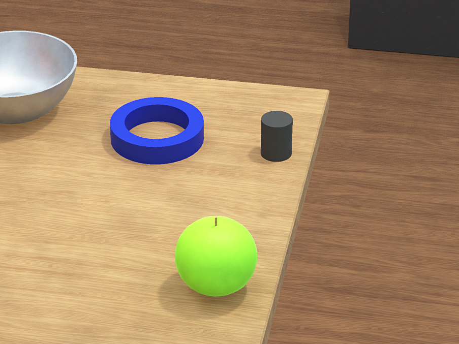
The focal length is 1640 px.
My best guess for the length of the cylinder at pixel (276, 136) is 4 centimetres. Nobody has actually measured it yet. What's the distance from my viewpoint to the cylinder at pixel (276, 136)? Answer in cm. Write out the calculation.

True span ≈ 5.8 cm
Endpoints: (276, 111), (276, 161)
Apparent span = 161 - 111 = 50 px
Distance from the camera = focal length · true span / apparent span = 1640 · 5.8 / 50 = 190.2 cm
